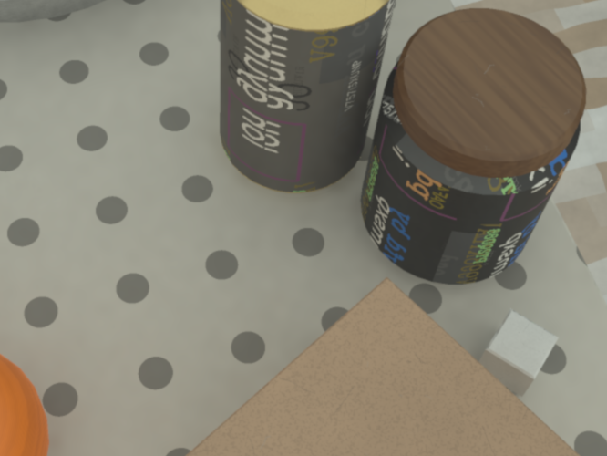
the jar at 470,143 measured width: 71 mm
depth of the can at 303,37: 383 mm
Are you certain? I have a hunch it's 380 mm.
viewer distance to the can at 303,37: 383 mm
